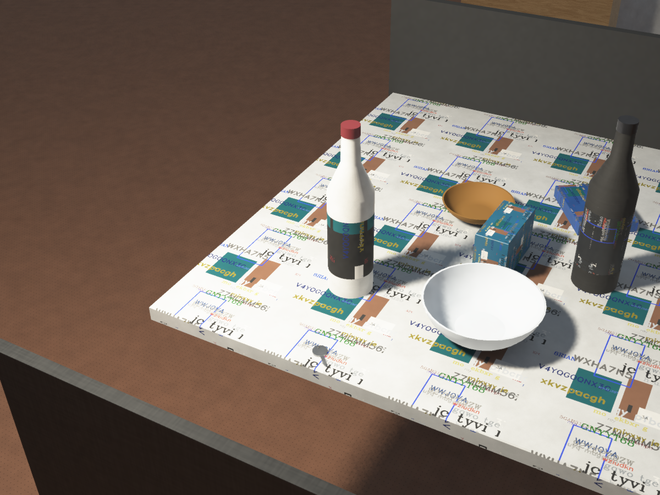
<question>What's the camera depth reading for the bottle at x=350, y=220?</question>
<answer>Roughly 1.27 m</answer>
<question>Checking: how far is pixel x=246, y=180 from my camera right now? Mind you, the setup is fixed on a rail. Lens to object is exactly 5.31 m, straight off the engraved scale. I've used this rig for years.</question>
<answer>5.31 m</answer>
